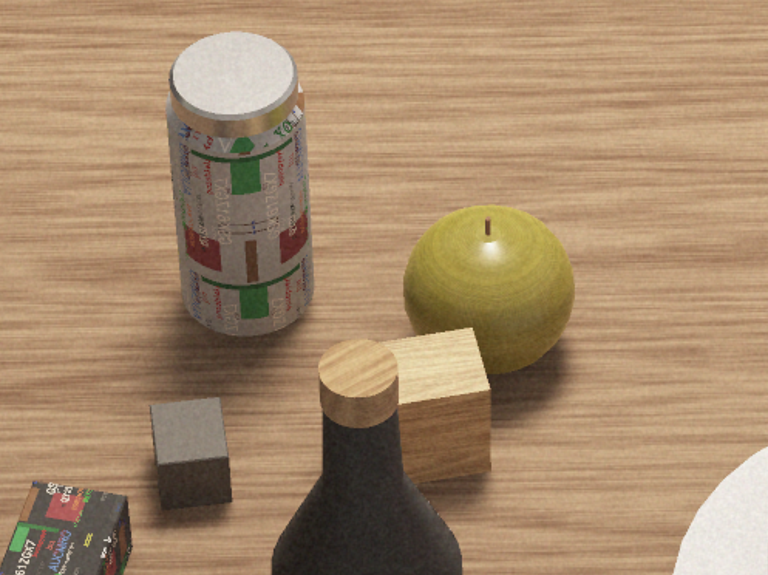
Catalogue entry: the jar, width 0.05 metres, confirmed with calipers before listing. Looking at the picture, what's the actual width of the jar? 0.05 metres wide.
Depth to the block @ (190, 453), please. Depth: 1.48 metres.
